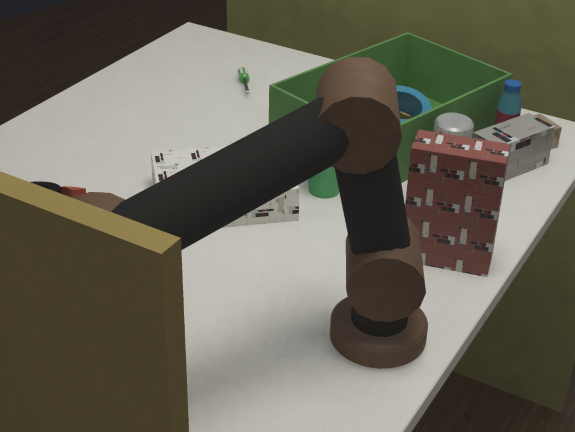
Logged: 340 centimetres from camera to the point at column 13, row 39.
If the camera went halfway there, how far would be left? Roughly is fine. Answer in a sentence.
Going by the figure you gave, it's 170 centimetres.
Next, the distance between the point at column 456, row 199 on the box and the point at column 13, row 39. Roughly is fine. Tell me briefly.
261 centimetres
